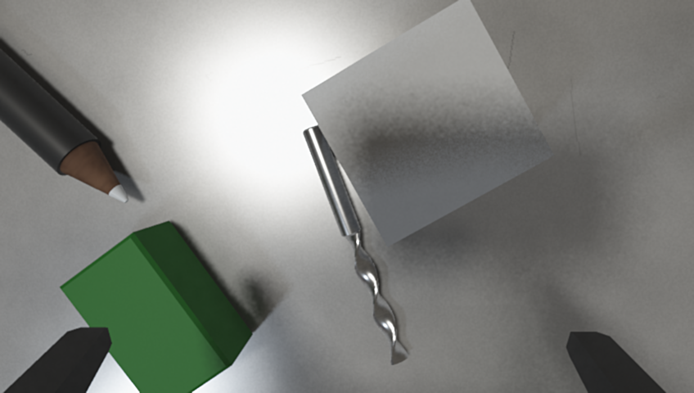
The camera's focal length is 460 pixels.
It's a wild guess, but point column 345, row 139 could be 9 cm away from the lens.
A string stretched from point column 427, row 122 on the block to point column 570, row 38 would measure 7 cm.
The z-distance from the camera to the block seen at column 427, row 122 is 11 cm.
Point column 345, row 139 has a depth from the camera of 11 cm.
